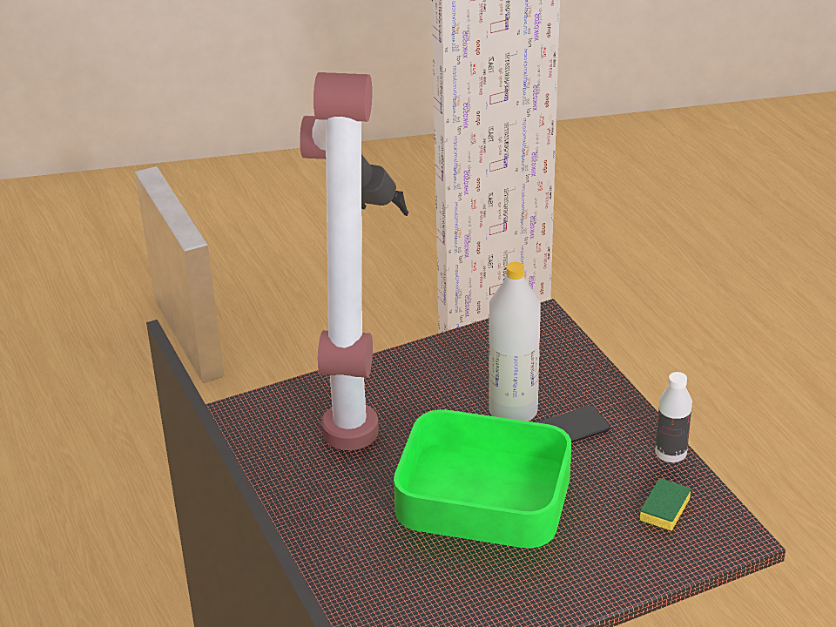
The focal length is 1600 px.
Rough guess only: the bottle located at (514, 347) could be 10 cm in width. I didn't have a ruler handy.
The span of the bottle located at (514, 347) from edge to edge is 9 cm.
